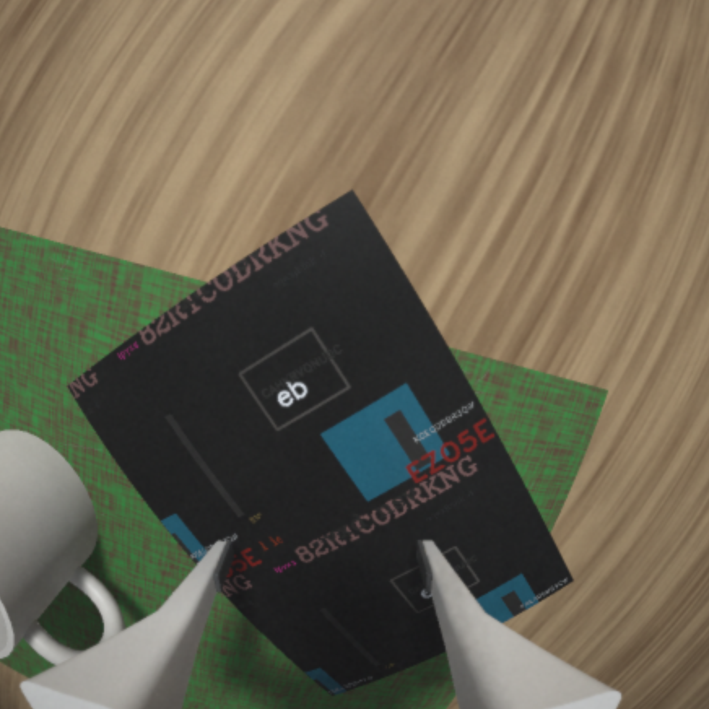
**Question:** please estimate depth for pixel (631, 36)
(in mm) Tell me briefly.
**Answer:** The depth at pixel (631, 36) is 146 millimetres.

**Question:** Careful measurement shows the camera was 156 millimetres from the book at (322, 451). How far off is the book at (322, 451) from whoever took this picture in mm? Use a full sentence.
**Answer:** The range from the camera to the book at (322, 451) is 156 millimetres.

